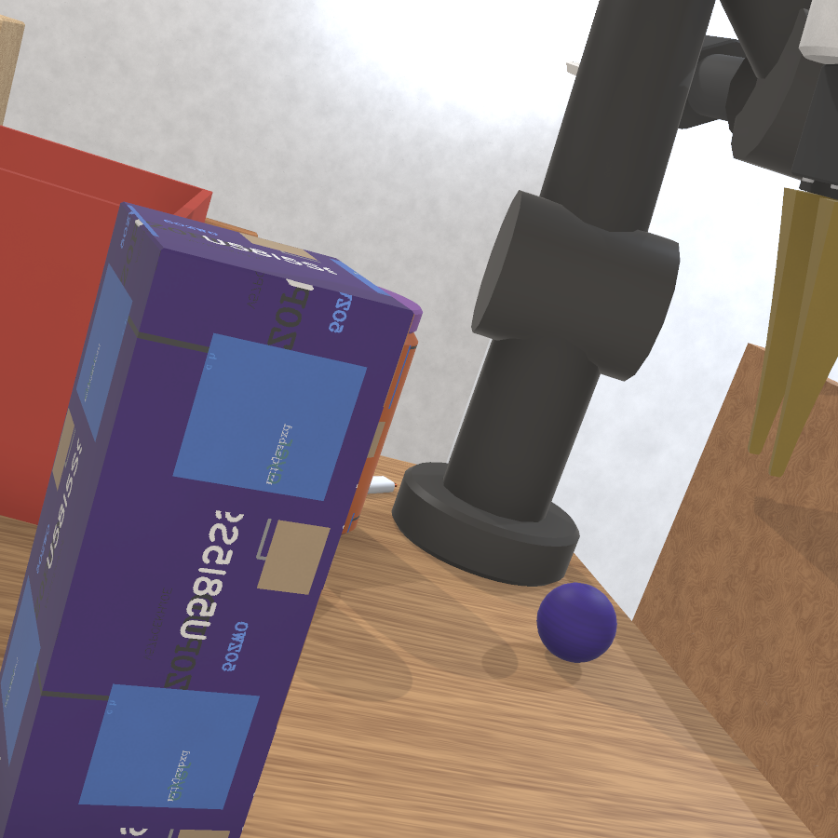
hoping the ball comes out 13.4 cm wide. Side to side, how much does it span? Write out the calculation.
Distance: about 60.3 cm
Opposite edges: (536, 622), (616, 622)
Span in pixels = 616 - 536 = 80 px
Focal length: about 1110 px
Physical span = distance * span in pixels / focal length = 60.3 * 80 / 1110 = 4.3 cm
